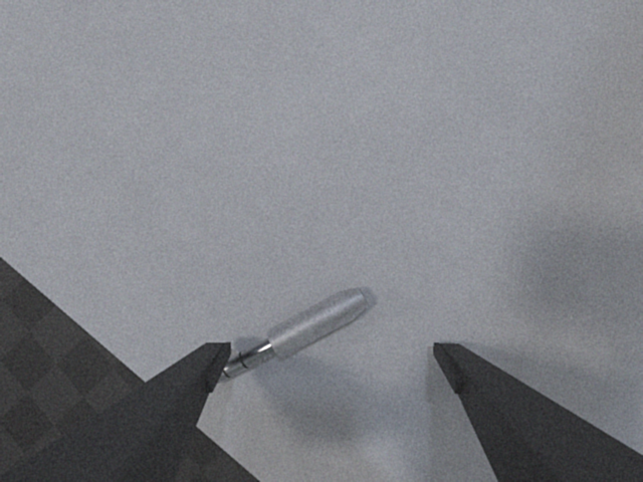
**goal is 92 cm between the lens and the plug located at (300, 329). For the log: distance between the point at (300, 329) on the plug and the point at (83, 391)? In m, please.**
approximately 0.095 m

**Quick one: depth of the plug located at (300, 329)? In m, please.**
approximately 0.131 m

